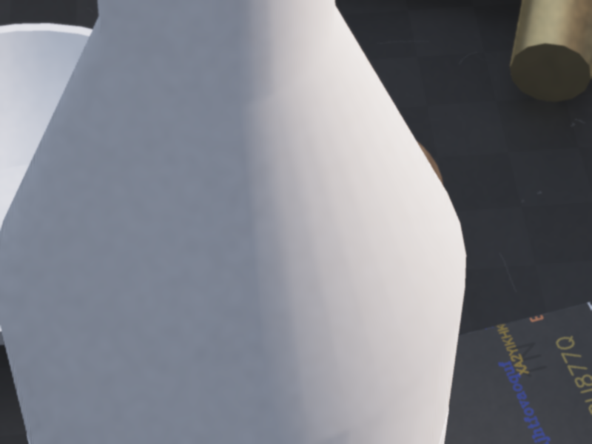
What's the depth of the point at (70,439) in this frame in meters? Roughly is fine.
0.24
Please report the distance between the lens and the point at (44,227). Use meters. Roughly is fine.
0.23
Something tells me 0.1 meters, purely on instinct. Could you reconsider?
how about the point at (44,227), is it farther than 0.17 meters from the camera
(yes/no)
yes
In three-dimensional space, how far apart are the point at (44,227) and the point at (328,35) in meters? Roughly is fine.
0.05
